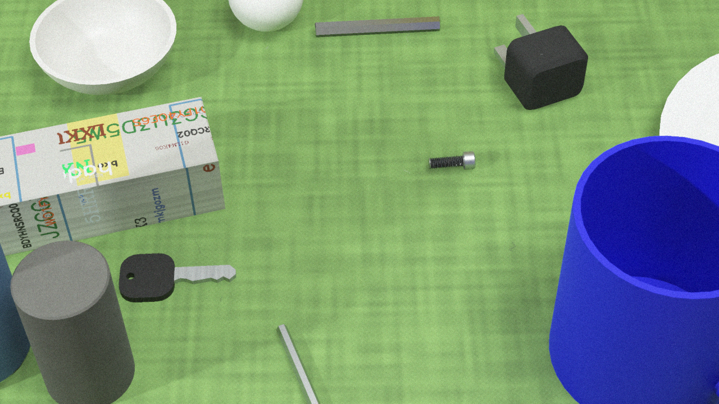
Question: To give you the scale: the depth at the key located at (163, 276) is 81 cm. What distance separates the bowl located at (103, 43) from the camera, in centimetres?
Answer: 94.6 cm

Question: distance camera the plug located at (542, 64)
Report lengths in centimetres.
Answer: 87.3 cm

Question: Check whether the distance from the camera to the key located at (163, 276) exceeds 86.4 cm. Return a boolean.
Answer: False

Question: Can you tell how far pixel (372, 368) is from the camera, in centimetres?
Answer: 77.1 cm

